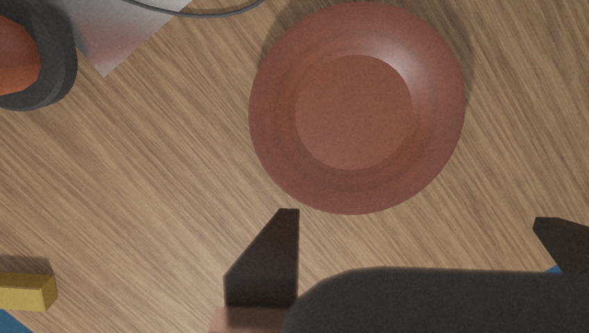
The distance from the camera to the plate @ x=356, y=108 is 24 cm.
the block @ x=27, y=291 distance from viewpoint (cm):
28
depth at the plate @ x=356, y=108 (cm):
24
